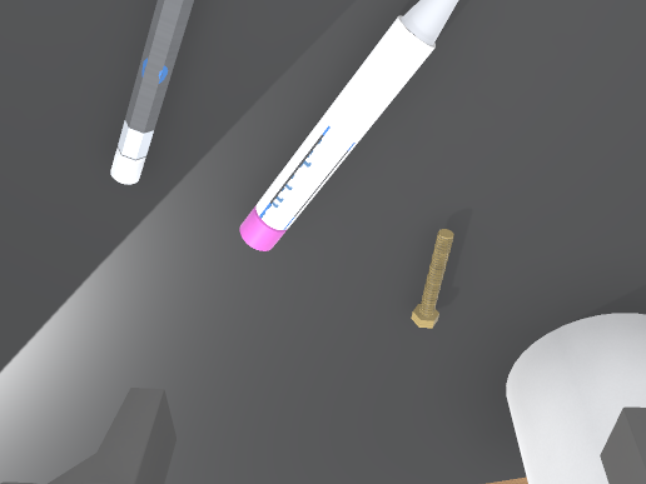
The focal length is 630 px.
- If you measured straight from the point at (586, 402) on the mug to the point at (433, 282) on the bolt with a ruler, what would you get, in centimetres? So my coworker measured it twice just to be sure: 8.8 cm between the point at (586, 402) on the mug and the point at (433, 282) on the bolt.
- 8.8 cm
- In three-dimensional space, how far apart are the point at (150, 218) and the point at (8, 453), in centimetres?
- 21.7 cm
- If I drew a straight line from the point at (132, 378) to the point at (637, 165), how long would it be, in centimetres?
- 27.8 cm
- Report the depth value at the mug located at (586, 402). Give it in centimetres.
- 28.5 cm
